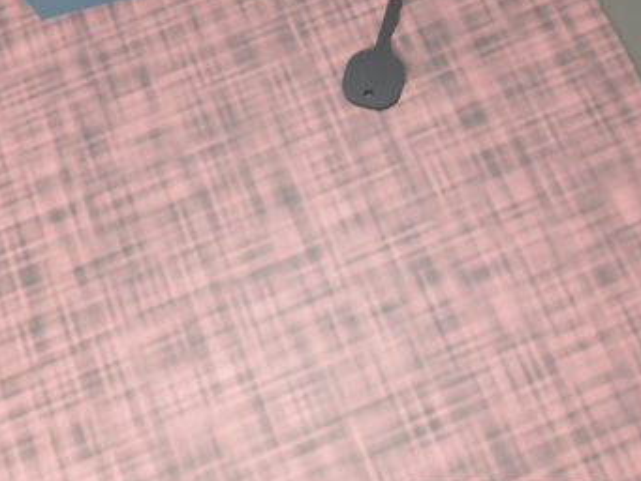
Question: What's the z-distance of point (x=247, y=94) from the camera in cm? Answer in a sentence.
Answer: I'd estimate 34.8 centimeters.

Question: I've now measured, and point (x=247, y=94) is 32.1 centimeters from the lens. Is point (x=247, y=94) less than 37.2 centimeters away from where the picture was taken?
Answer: Yes.

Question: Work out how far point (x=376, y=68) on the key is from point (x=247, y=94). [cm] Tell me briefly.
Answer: Straight line: 5.1 centimeters.

